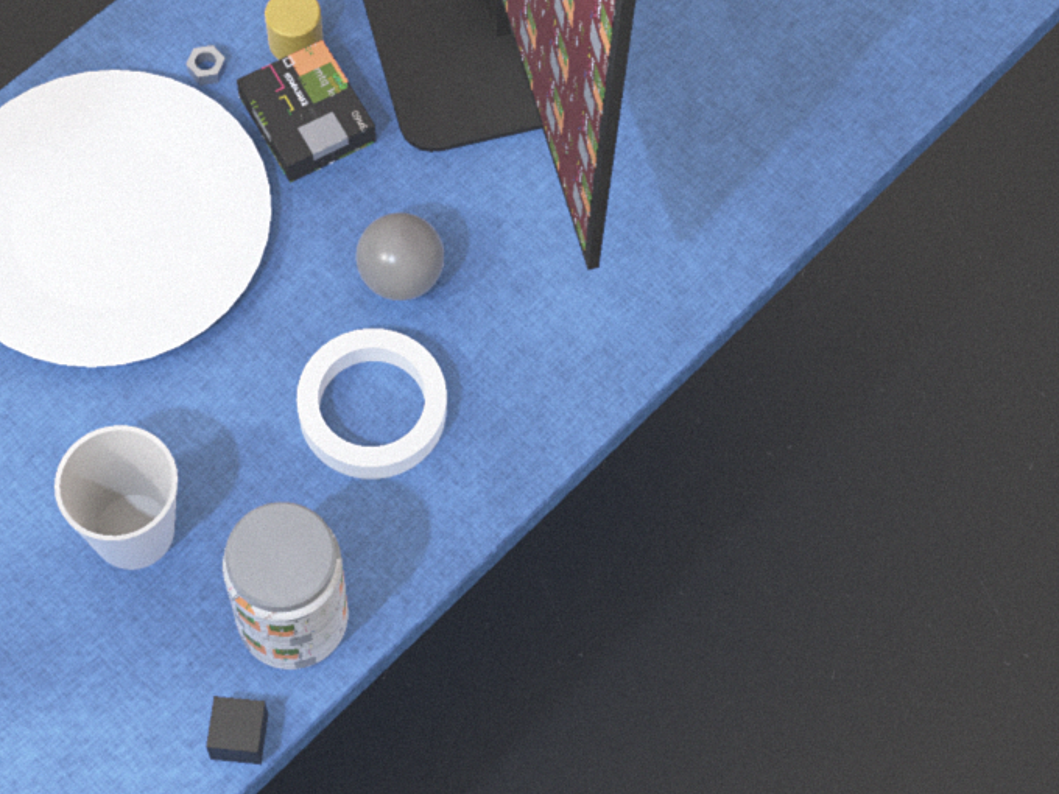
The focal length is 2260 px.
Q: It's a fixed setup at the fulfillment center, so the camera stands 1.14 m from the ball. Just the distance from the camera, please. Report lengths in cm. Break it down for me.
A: Depth = 114.0 cm (from the question)
There's nothing to calculate: the depth is 114.0 cm.
